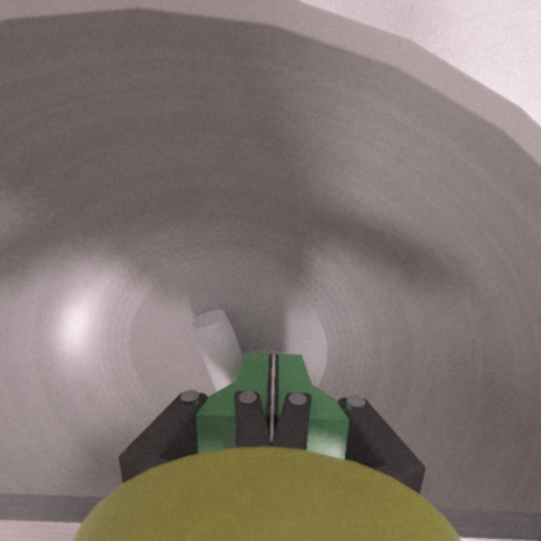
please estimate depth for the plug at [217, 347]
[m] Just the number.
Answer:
0.113
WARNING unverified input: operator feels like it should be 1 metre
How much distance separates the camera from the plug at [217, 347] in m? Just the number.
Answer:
0.113
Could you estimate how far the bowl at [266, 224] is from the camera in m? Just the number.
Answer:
0.107
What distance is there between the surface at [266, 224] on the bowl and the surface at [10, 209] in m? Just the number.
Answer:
0.066
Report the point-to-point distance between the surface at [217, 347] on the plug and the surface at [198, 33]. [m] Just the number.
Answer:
0.089
